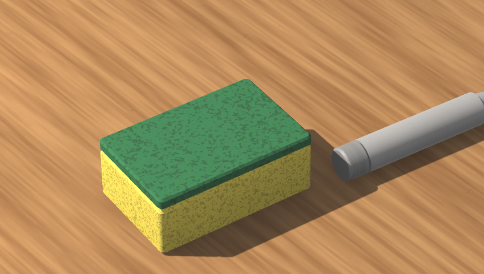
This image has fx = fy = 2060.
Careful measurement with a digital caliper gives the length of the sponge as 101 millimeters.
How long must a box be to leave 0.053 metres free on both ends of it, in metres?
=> 0.207 metres
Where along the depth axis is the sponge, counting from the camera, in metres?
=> About 1.018 metres
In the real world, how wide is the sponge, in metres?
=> About 0.067 metres
